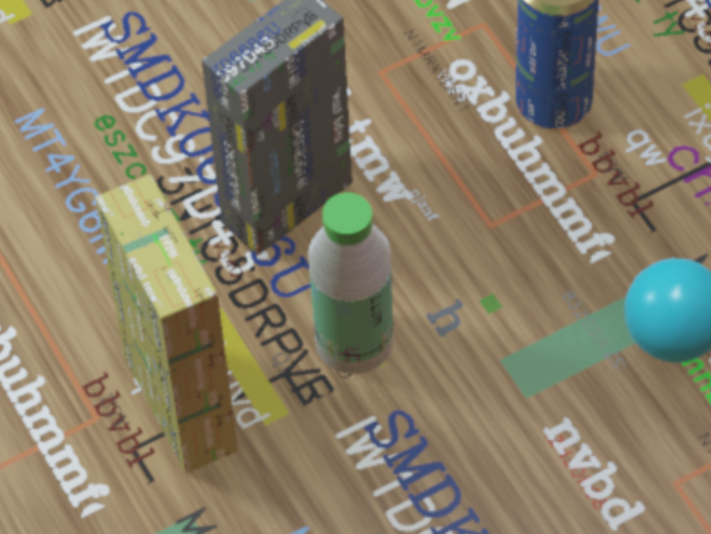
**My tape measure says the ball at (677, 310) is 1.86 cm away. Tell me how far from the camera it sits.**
1.86 cm can't be right. It looks like about 1.86 meters.

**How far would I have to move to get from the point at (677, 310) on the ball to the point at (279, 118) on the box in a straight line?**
0.28 meters.

